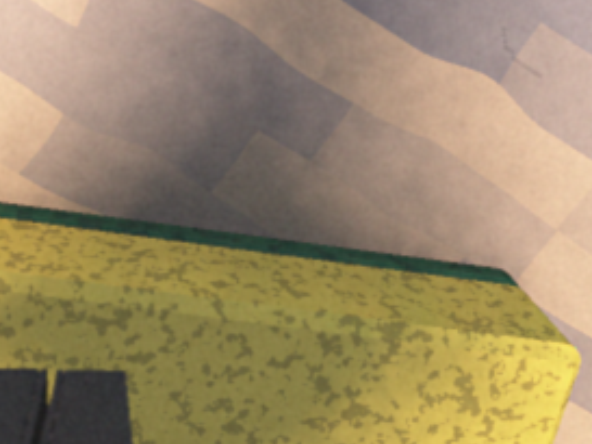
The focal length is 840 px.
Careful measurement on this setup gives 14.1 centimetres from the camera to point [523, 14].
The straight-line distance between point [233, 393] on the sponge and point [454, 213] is 5.2 centimetres.
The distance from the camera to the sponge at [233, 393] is 12.6 centimetres.
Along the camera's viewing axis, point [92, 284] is 11.8 centimetres out.
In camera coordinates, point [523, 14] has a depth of 14.1 centimetres.
